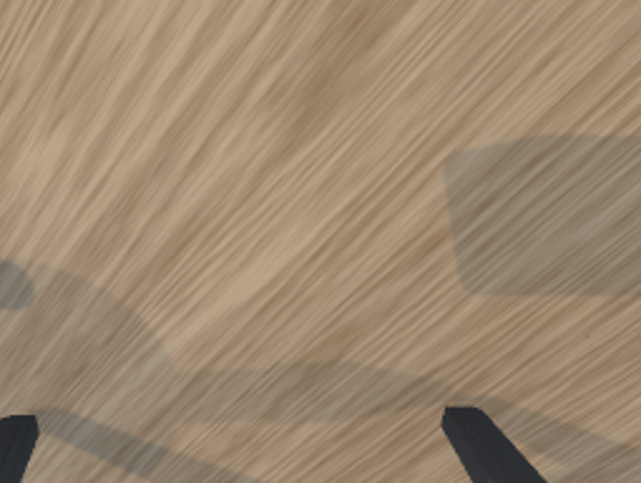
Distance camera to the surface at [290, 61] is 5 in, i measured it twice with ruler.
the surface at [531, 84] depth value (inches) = 5.7
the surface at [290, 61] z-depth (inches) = 5
